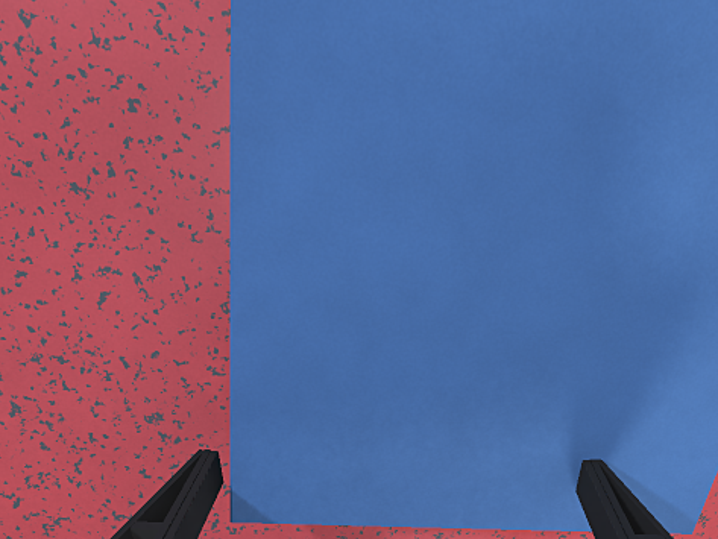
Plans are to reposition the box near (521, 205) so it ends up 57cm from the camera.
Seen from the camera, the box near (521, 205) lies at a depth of 10.5cm.
